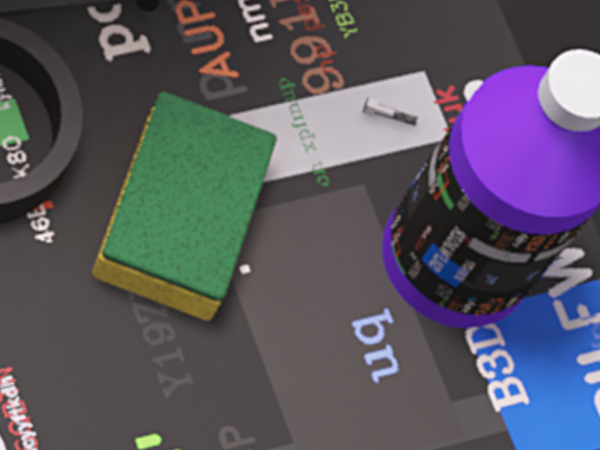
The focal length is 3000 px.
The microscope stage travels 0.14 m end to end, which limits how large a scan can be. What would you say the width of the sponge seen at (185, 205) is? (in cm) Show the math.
Depth: about 131.8 cm
Edges: (125, 184), (245, 227)
Apparent size = sqrt((245 - 125)^2 + (227 - 184)^2) = 127 px
Real size = depth * apparent size / focal length = 131.8 * 127 / 3000 = 5.6 cm
